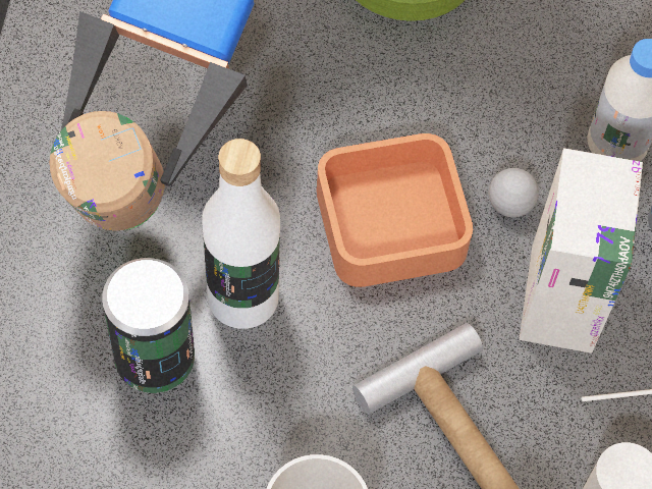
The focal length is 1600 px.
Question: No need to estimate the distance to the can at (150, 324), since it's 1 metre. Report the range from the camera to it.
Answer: 1 metre

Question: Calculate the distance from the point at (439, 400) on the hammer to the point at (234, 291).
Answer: roughly 0.15 metres

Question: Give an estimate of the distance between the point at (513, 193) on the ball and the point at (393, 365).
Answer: roughly 0.15 metres

